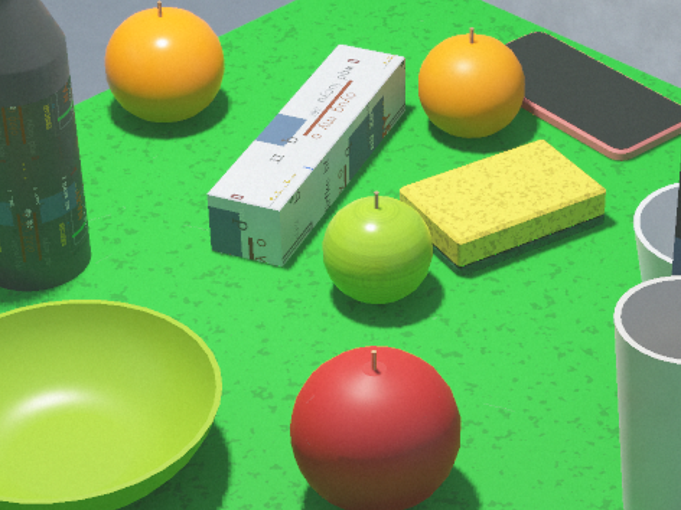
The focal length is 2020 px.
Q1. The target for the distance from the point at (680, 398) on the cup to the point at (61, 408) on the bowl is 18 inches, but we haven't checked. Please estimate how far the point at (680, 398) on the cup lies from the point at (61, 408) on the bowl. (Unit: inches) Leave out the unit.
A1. 13

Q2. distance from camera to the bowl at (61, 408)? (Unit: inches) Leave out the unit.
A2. 41

